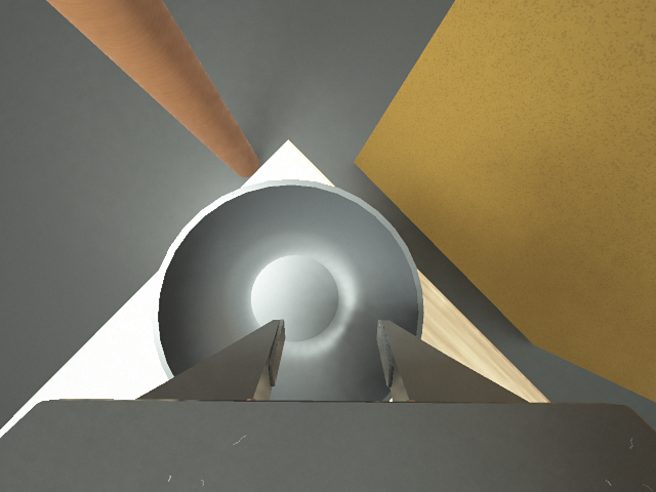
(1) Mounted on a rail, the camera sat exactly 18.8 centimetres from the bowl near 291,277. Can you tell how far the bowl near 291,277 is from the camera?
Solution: 18.8 centimetres.
